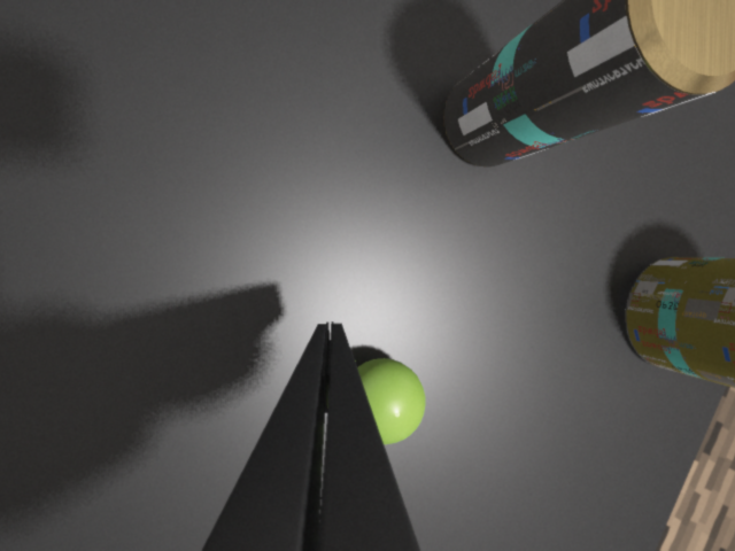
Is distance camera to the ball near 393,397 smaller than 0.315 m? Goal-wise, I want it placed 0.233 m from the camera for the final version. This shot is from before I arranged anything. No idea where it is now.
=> Yes
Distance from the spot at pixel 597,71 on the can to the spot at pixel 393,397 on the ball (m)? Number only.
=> 0.155
